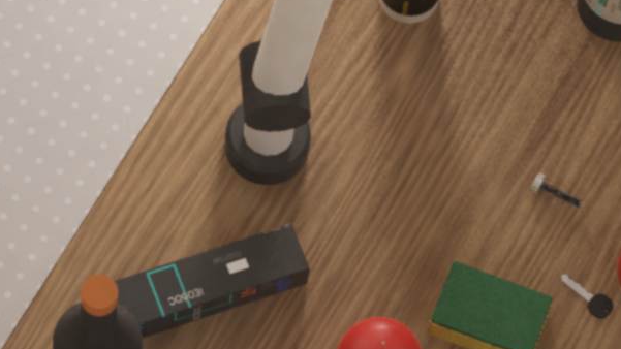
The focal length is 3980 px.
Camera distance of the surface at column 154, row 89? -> 14 ft.
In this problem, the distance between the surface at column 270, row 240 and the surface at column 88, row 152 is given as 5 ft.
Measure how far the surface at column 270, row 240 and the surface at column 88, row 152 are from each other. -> 5 ft.
